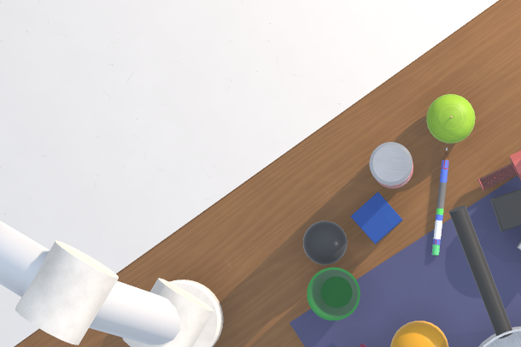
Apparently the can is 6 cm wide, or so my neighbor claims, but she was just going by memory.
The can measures 5 cm across.
